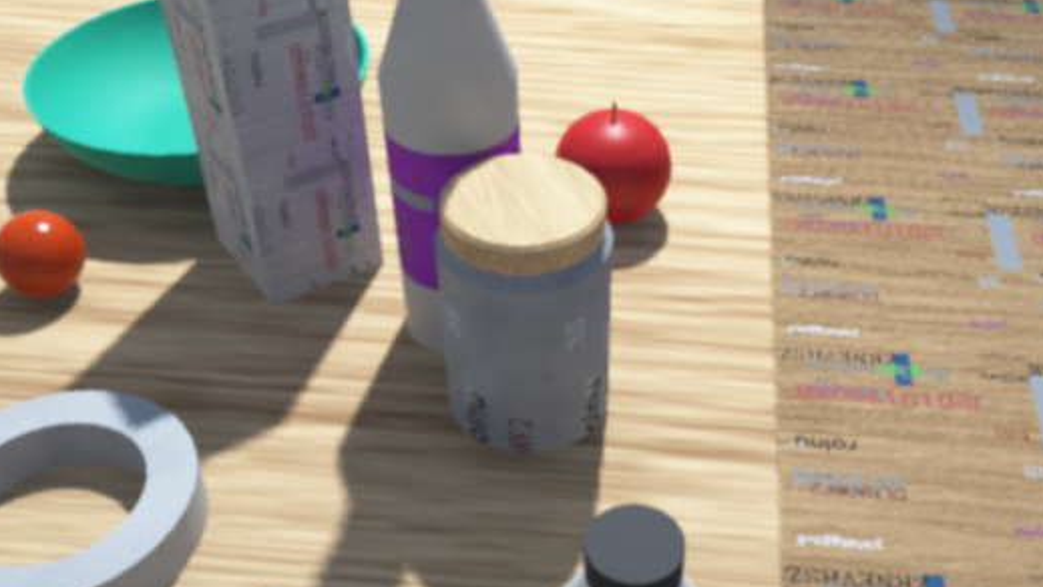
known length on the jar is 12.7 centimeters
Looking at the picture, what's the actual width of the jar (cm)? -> 6.9 centimeters.
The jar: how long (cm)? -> 12.7 centimeters.
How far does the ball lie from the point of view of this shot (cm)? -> 57.9 centimeters.
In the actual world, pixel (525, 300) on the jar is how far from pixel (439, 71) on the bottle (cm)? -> 10.1 centimeters.
